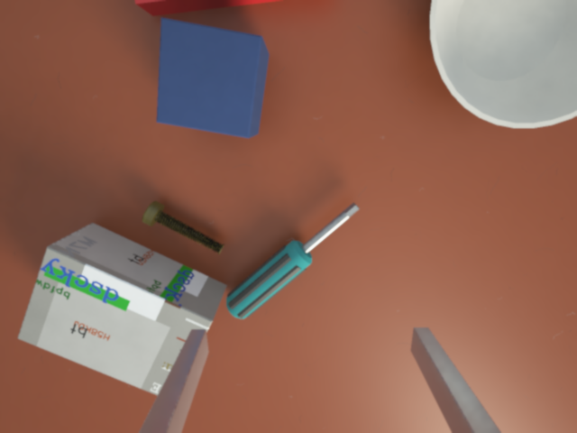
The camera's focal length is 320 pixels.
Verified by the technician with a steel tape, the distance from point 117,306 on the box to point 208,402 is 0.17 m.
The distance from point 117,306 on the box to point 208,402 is 0.17 m.
